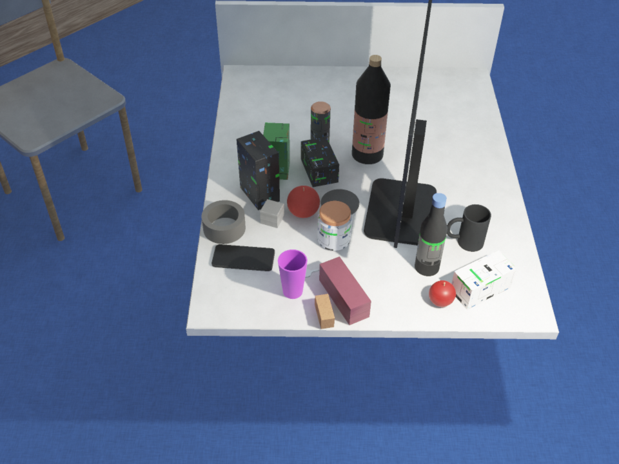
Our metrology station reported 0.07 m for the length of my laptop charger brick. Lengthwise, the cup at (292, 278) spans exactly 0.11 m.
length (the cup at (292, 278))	0.11 m
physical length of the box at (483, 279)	0.14 m
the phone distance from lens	1.76 m
